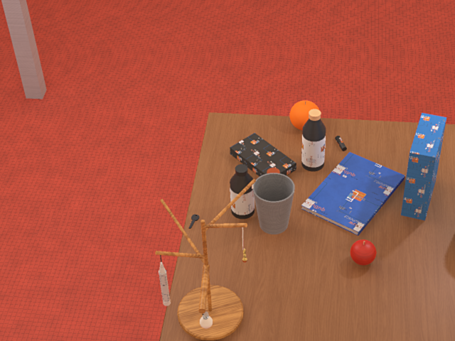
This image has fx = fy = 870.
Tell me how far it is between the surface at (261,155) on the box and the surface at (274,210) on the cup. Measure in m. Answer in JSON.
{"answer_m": 0.46}
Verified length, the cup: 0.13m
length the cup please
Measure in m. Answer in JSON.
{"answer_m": 0.13}
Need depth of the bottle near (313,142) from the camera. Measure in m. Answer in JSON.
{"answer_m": 2.21}
